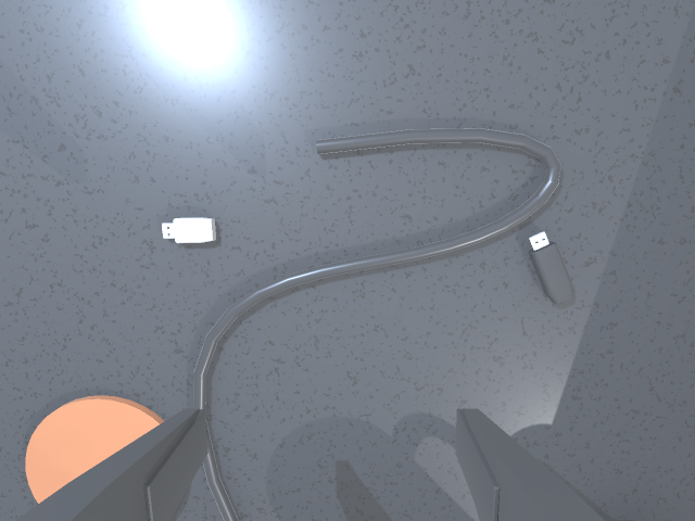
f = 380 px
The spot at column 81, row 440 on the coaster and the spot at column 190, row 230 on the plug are 14 cm apart.
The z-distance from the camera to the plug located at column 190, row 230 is 19 cm.
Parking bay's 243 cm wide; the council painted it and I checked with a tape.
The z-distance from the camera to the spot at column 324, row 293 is 20 cm.
